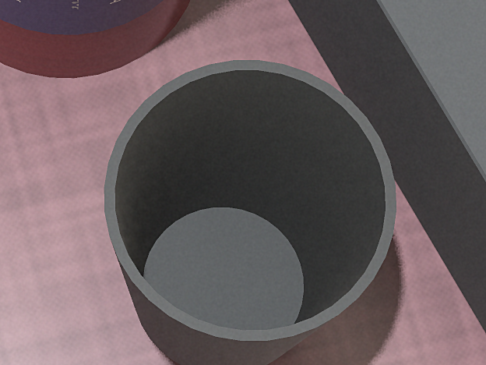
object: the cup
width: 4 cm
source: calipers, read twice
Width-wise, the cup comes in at 4 cm.
